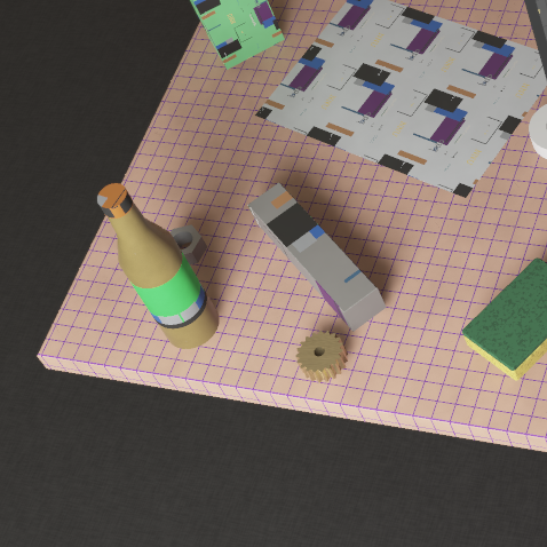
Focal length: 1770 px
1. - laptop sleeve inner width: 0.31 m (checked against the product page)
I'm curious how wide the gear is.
about 0.05 m
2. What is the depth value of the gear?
about 1.79 m
